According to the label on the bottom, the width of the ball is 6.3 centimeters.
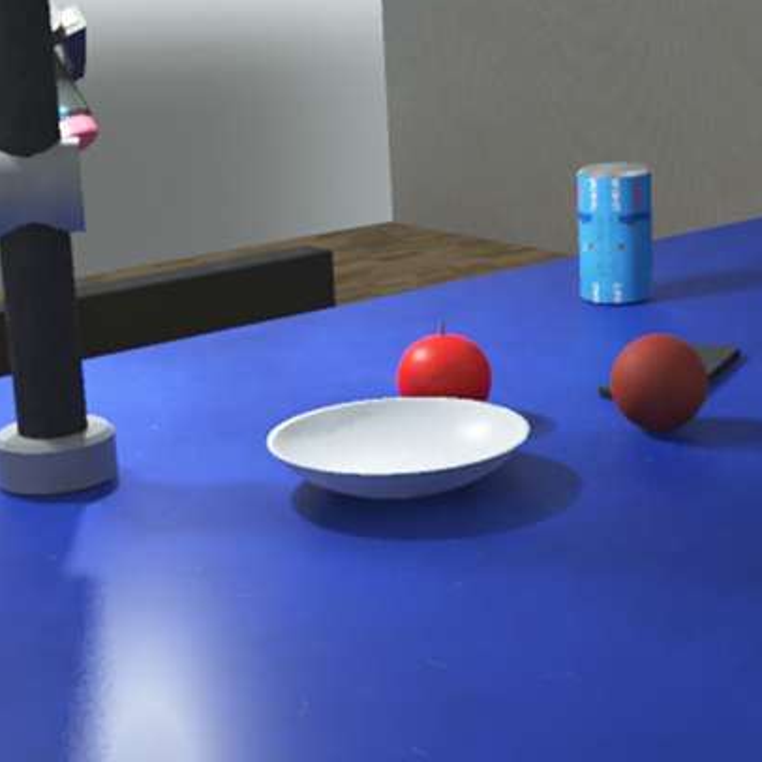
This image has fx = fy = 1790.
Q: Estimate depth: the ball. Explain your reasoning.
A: Real span: about 6.3 cm (from the question)
Endpoints: (610, 382), (706, 382)
Span in the image = 706 - 610 = 96 px
Distance from the camera = focal length * real span / span in the image = 1790 * 6.3 / 96 = 117.5 cm
